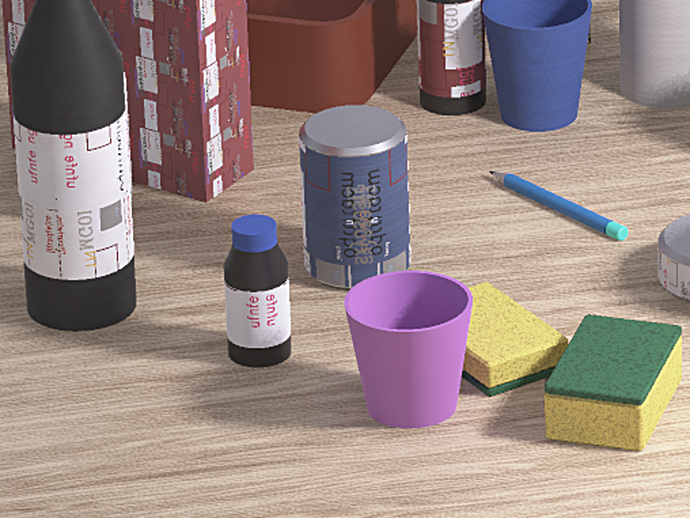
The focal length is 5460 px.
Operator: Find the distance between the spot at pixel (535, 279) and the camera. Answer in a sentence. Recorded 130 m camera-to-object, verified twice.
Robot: I think there's been a mix-up: it looks like 3.77 m, not 130 m.
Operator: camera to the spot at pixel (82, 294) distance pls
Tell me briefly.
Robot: Close to 3.71 m.
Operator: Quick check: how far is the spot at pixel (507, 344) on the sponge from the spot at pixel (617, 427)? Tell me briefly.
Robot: Roughly 0.12 m in a straight line.
